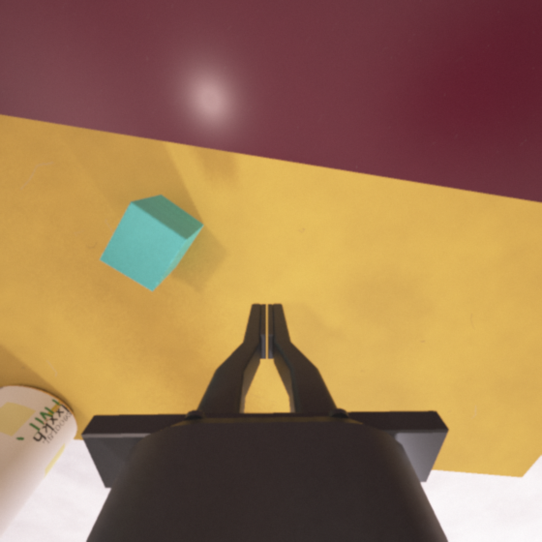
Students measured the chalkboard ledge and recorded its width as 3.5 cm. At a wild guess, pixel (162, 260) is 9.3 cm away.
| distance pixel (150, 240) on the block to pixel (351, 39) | 78.7 cm. |
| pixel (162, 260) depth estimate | 12.3 cm. |
